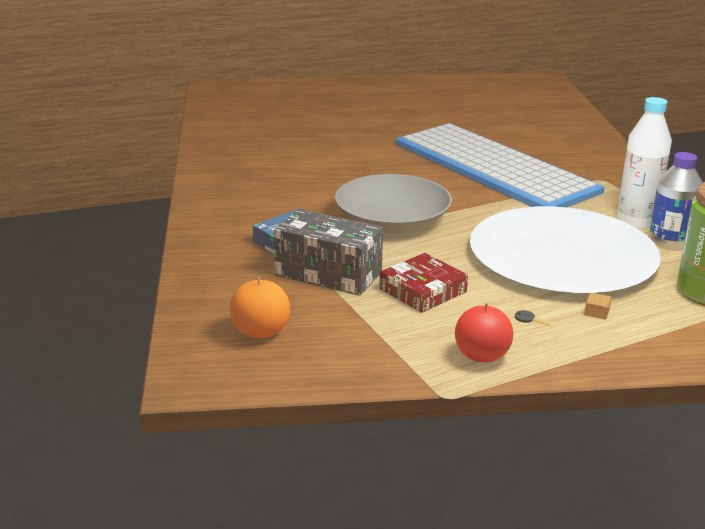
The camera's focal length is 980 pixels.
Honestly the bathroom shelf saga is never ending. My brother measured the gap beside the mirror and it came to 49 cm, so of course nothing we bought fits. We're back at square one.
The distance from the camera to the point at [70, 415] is 241 cm.
